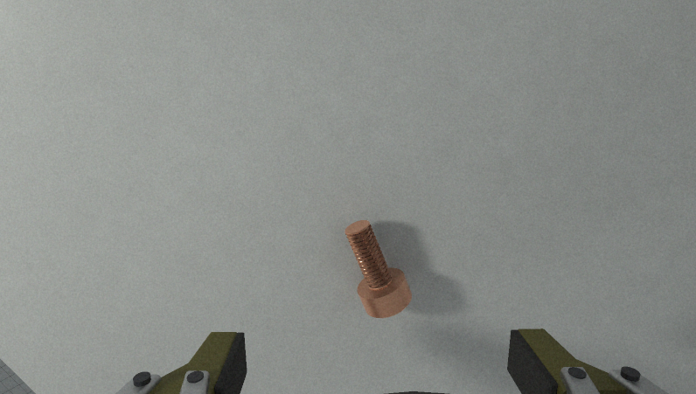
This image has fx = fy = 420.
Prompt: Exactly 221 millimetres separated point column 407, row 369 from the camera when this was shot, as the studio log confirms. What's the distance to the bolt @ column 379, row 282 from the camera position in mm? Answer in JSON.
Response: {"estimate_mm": 185}

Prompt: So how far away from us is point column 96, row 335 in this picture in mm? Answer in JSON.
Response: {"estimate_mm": 200}

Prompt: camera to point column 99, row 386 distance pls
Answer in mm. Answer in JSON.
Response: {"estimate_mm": 209}

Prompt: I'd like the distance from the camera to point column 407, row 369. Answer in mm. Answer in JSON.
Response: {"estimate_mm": 221}

